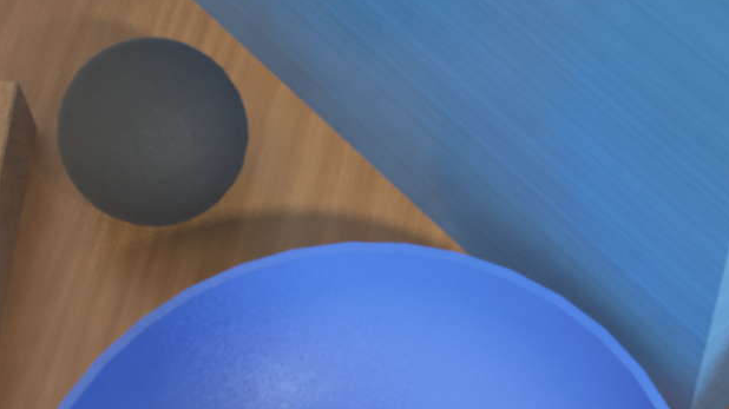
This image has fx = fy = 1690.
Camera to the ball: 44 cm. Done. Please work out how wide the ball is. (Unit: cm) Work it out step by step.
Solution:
Depth ≈ 44.0 cm (from the question)
Opposite edges: (66, 89), (237, 174)
Span in pixels = √((237 − 66)² + (174 − 89)²) = 191 px
Real span = depth × span in pixels ÷ focal length = 44.0 × 191 ÷ 1690 = 5.0 cm
